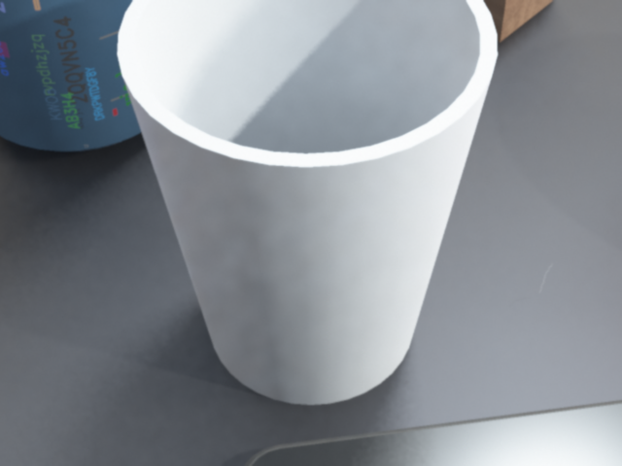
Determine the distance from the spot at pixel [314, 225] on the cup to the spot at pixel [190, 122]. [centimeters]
Approximately 5.5 cm
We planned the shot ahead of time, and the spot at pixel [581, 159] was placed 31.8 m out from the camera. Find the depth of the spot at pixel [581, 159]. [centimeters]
It looks closer to 31.8 cm, so I'd double-check that 31.8 m.
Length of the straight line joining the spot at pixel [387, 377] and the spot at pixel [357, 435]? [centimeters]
Approximately 2.3 cm
